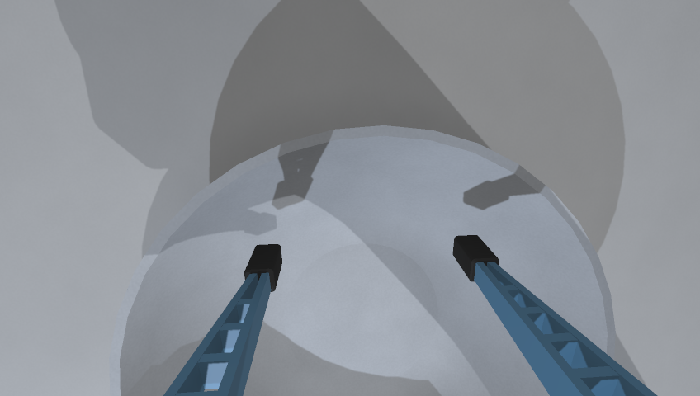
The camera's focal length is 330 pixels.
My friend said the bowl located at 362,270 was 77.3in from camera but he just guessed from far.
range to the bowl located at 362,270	5.8in
